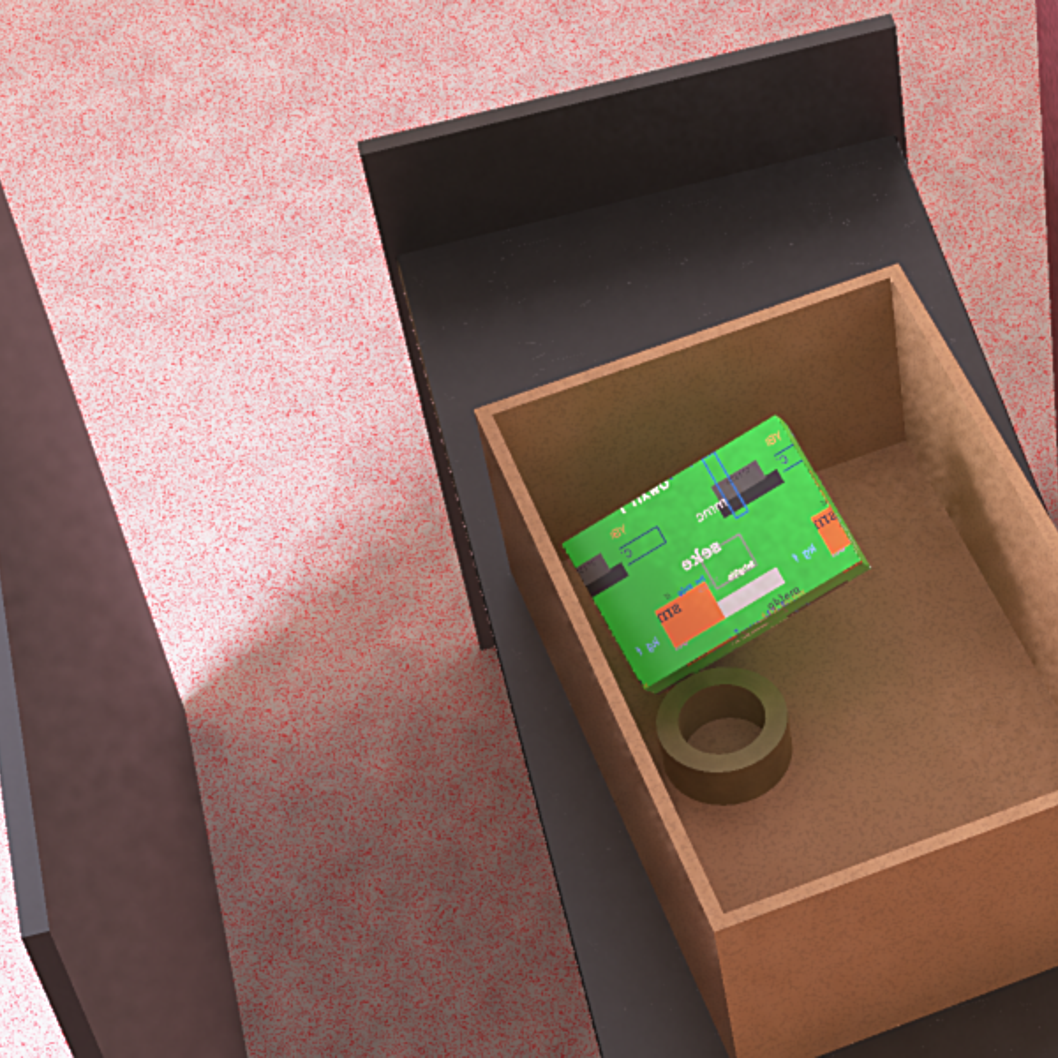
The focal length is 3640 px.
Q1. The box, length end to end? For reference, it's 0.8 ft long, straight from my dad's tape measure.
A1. 0.8 ft

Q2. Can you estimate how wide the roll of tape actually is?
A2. 0.4 ft

